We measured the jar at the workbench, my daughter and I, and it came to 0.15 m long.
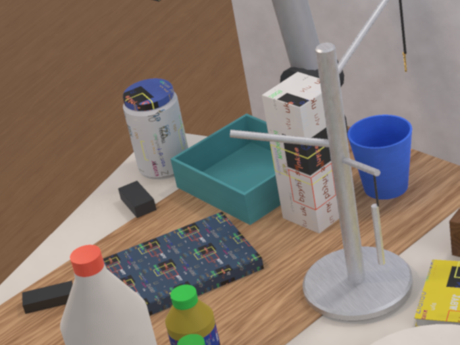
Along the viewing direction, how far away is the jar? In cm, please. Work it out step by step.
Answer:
True size = 15.0 cm (from the question)
Opposite edges: (144, 79), (168, 177)
Size in pixels = sqrt((168 - 144)^2 + (177 - 79)^2) = 101 px
Focal length ≈ 1170 px
Distance from the camera = focal length * true size / size in pixels = 1170 * 15.0 / 101 = 173.8 cm
